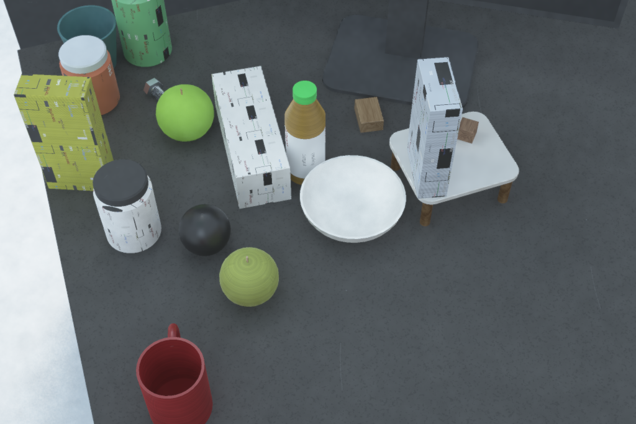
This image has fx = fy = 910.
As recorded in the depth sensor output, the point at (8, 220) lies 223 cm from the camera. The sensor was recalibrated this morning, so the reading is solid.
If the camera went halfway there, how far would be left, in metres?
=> 1.115 m
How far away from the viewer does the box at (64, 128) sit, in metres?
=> 1.135 m
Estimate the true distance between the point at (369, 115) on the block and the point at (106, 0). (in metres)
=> 0.599 m
